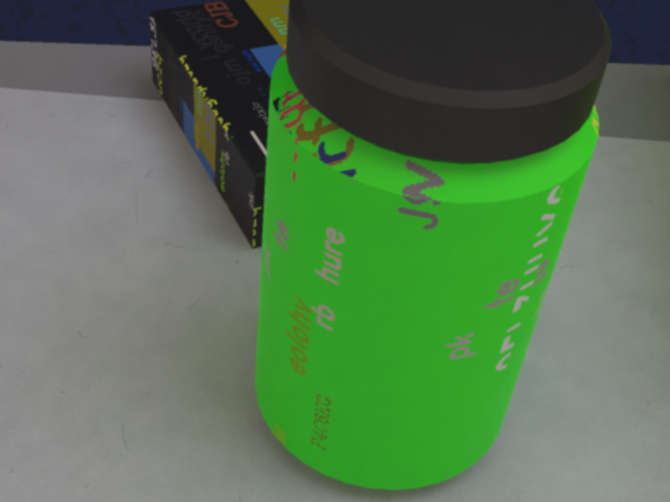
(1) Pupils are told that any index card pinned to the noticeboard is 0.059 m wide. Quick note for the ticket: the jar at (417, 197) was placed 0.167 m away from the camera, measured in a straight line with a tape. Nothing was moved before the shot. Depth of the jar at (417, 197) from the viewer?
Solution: 0.167 m
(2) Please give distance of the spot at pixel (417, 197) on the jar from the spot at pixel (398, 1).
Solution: 0.035 m
